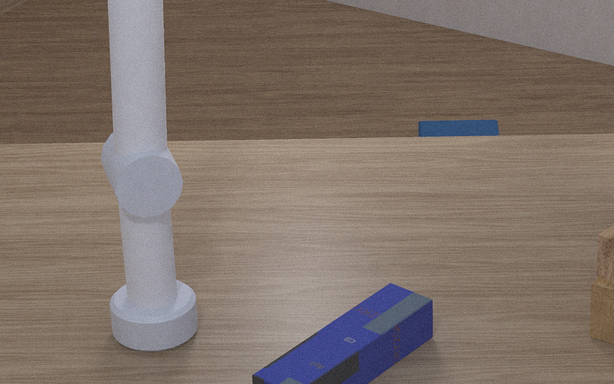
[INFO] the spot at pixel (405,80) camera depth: 430 cm
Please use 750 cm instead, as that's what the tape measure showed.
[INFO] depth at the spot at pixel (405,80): 750 cm
